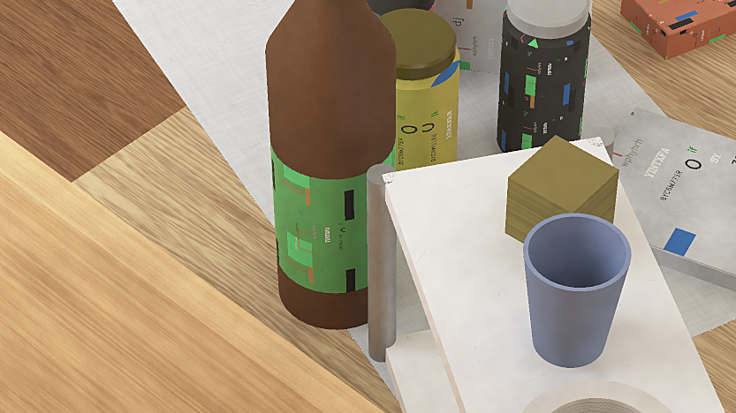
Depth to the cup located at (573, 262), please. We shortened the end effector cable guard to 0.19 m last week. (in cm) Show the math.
Physical size ≈ 5.6 cm
Edge pixels: (527, 290), (621, 290)
Size in pixels = 621 − 527 = 94 px
Focal length ≈ 2190 px
Depth = focal length × physical size ÷ size in pixels = 2190 × 5.6 ÷ 94 = 130.5 cm
